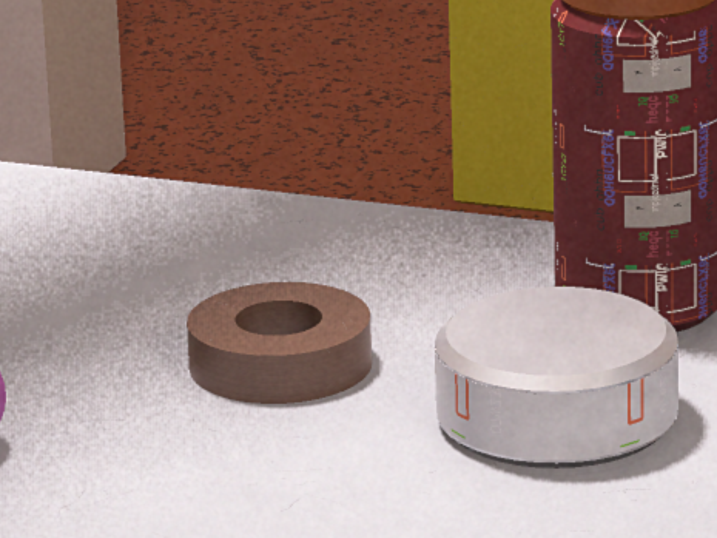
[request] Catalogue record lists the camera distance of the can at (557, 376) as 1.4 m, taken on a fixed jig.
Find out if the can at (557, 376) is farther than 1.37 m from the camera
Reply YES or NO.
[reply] YES
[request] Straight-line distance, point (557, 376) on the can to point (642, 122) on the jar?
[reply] 0.13 m
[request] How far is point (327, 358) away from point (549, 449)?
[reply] 0.11 m
